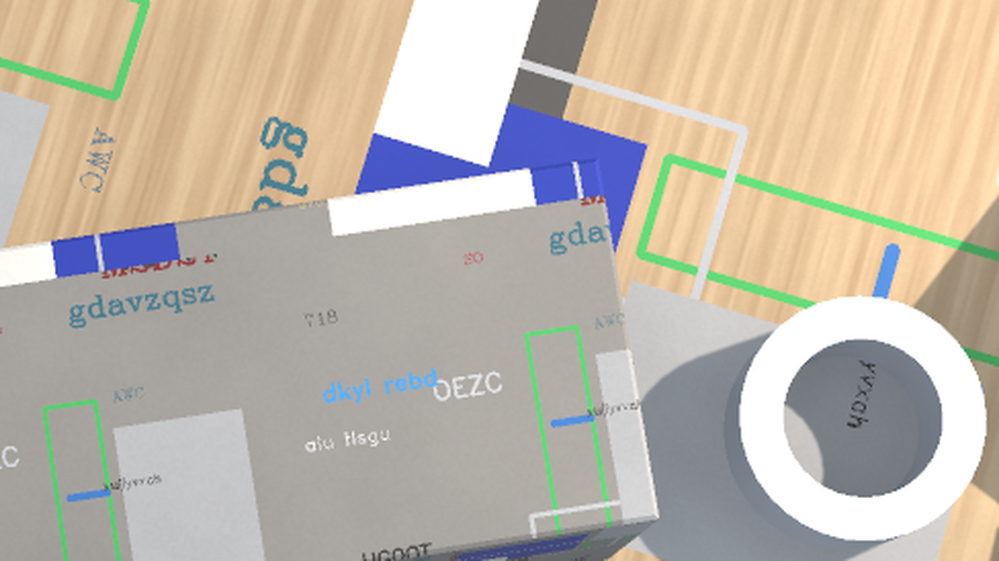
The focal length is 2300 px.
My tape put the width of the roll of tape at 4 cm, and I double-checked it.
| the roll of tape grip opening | 4 cm |
